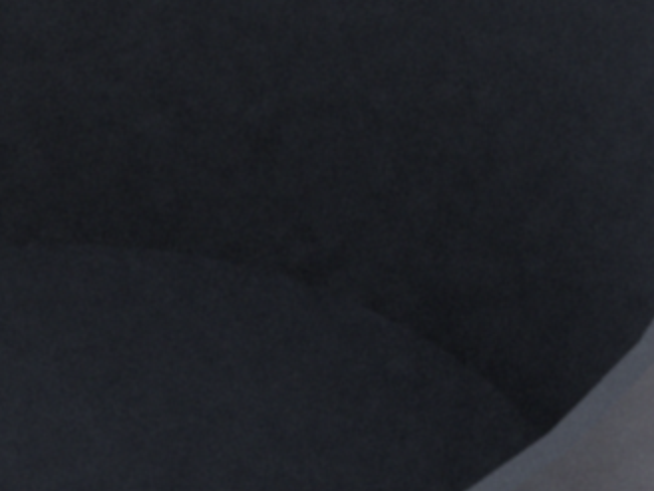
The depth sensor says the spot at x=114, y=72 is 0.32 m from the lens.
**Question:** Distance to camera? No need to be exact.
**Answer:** 0.32 m

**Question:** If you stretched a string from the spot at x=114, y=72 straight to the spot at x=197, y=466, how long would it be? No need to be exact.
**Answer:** 0.05 m

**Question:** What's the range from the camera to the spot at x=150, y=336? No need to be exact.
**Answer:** 0.32 m

